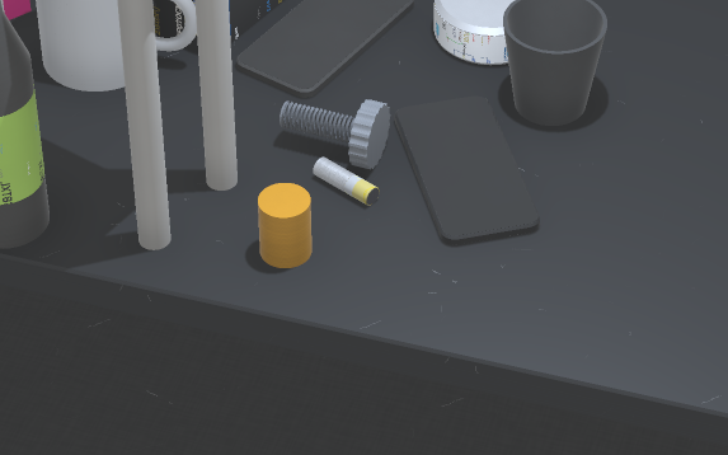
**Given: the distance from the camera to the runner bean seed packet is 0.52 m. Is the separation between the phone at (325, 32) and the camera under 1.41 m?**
No

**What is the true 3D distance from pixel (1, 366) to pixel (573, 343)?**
Around 0.99 m

